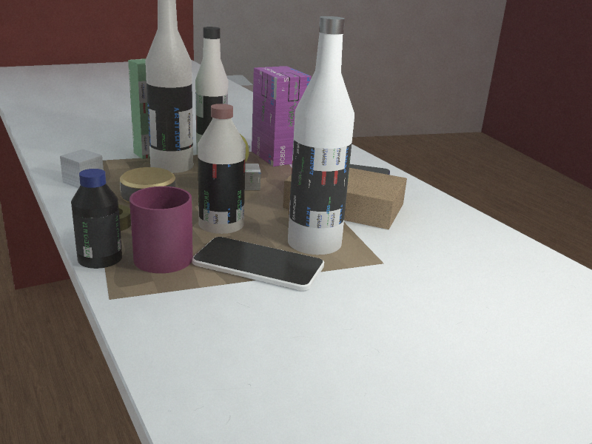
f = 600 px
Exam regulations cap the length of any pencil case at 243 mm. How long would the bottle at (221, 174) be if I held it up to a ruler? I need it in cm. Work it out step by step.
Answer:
Distance from the camera ≈ 82.8 cm
Endpoints: (221, 103), (221, 233)
Span in pixels = 233 − 103 = 130 px
Actual span = distance from the camera × span in pixels ÷ focal length = 82.8 × 130 ÷ 600 = 17.9 cm
